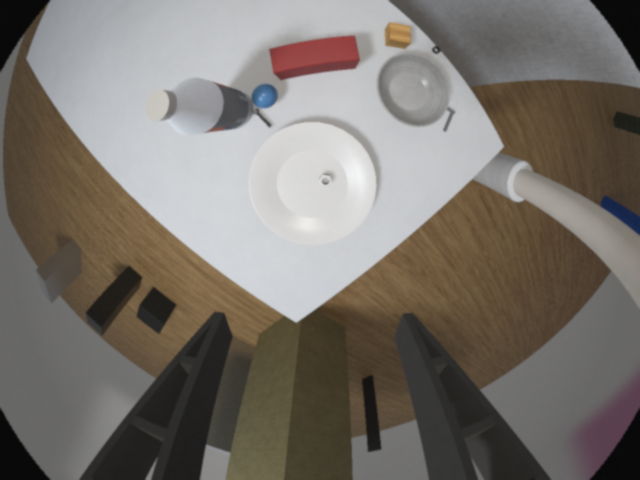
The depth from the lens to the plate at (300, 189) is 36.7 cm.
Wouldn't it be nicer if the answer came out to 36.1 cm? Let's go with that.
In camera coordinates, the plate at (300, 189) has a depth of 36.7 cm.
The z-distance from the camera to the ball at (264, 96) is 26.4 cm.
